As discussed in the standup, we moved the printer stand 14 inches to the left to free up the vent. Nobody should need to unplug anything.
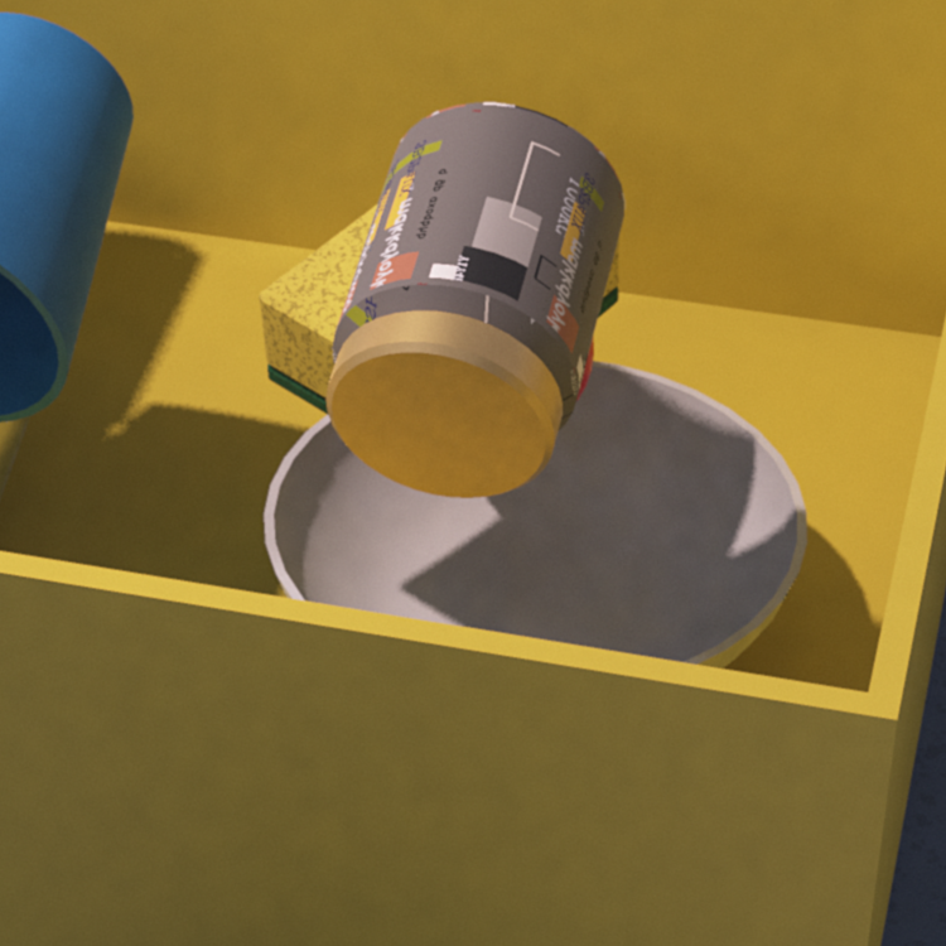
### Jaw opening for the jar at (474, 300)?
approximately 2.6 inches

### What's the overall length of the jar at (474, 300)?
approximately 4.3 inches

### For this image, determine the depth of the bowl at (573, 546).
approximately 36.5 inches

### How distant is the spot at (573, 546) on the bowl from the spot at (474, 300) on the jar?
approximately 7.9 inches

